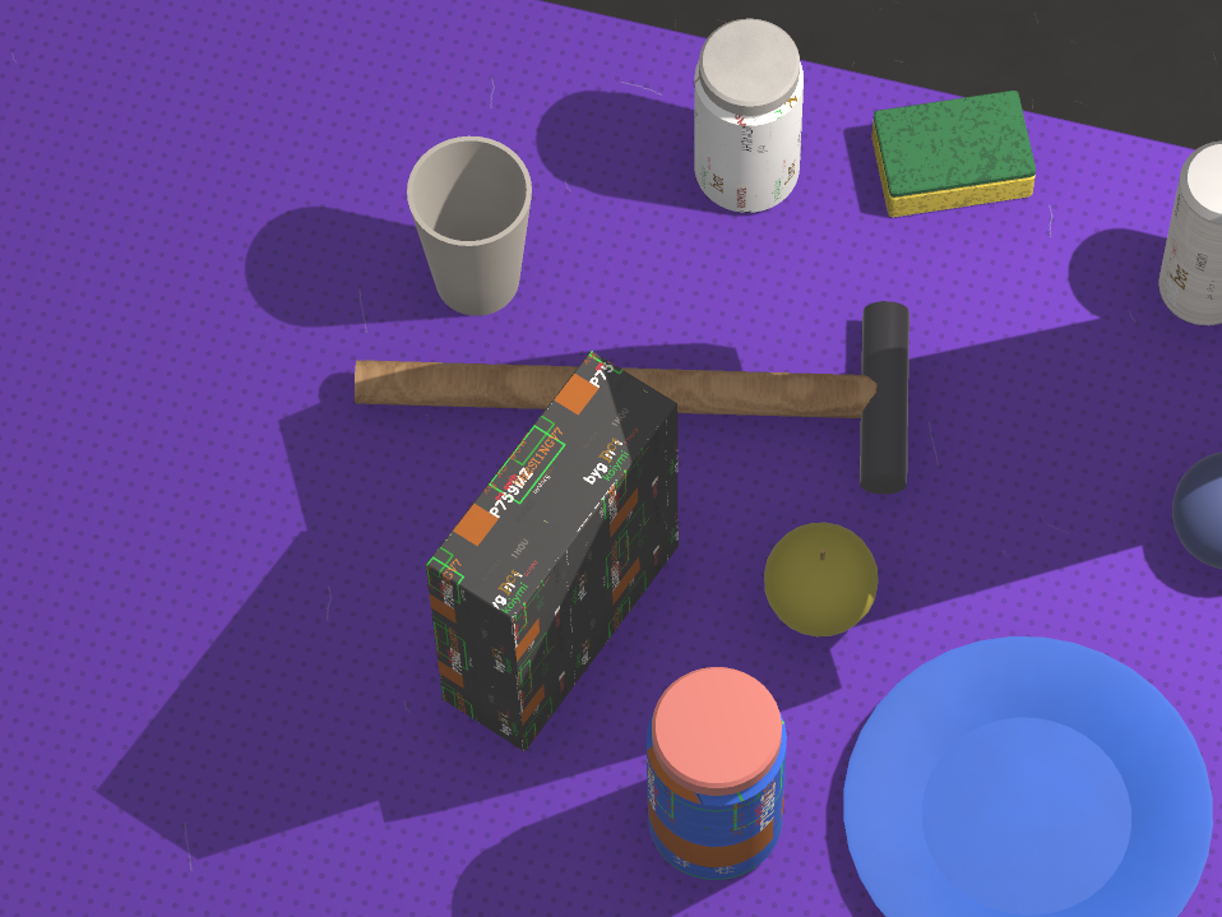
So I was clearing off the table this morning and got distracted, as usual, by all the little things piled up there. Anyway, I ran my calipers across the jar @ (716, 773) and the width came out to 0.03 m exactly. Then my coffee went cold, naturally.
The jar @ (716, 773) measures 0.03 m across.
